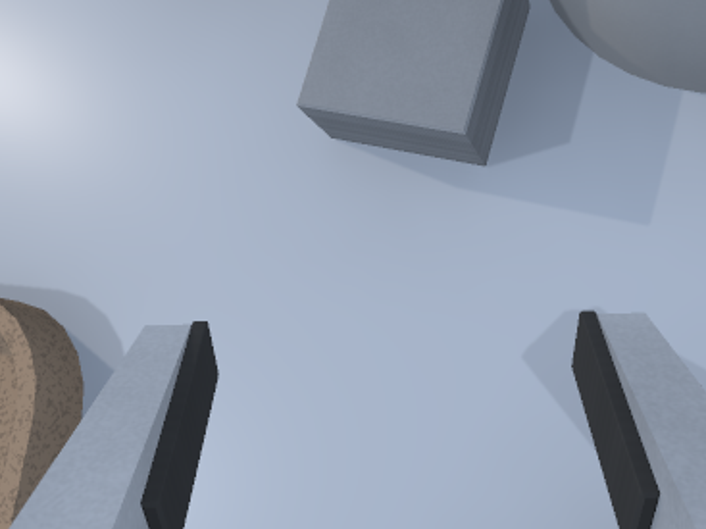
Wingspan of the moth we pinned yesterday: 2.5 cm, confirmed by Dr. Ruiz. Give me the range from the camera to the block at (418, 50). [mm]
163 millimeters

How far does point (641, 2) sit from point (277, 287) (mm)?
101 millimeters

